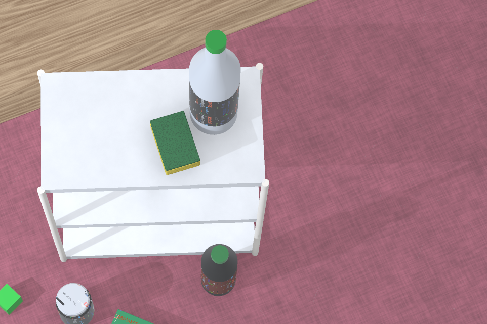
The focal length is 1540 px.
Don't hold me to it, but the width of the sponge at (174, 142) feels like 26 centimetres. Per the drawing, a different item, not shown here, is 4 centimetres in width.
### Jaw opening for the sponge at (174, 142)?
I'd say 6 centimetres.

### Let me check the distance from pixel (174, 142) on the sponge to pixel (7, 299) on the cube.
approx 55 centimetres

